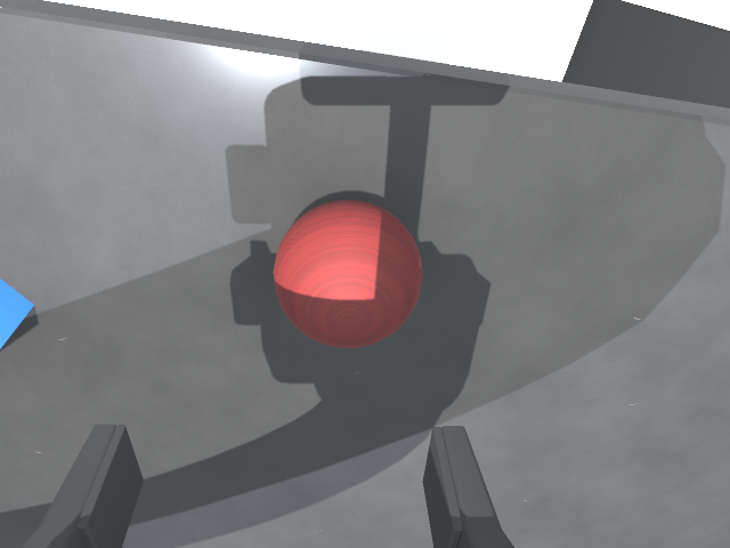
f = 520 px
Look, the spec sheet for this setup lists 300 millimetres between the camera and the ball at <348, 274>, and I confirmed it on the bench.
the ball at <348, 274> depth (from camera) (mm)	300
